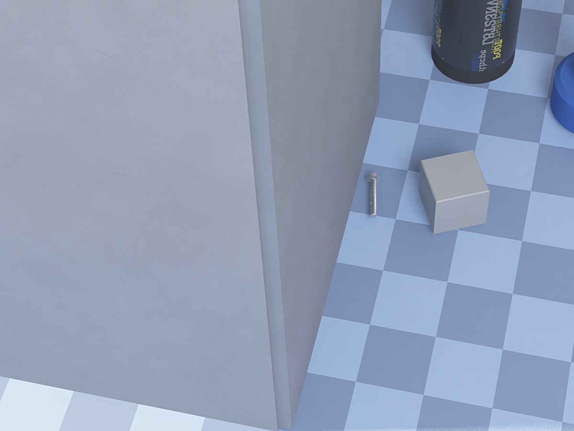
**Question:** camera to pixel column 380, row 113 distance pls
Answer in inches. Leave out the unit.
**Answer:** 42.3

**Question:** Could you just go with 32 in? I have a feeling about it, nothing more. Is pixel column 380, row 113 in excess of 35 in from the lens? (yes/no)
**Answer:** Yes.

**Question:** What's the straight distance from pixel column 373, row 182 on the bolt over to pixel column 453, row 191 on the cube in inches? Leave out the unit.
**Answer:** 2.8

